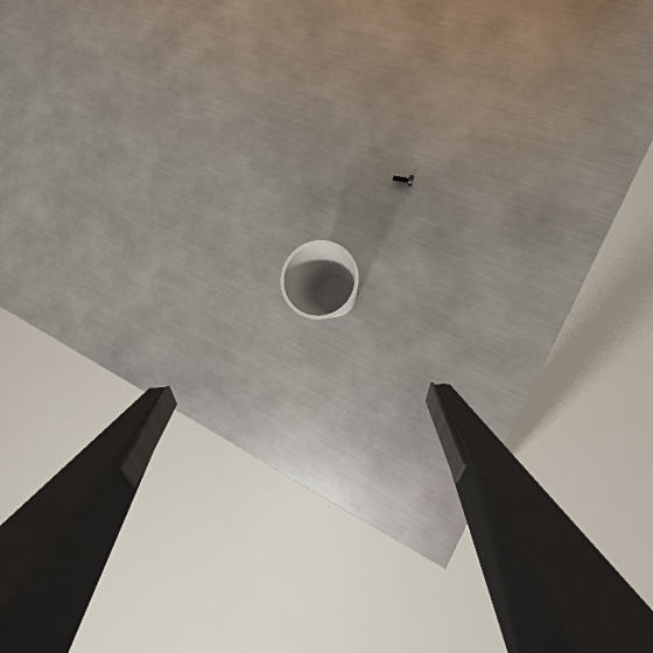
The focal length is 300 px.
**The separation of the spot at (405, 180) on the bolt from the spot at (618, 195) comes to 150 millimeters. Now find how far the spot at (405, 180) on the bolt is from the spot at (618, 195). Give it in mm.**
150

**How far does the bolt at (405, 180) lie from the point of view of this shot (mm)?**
237

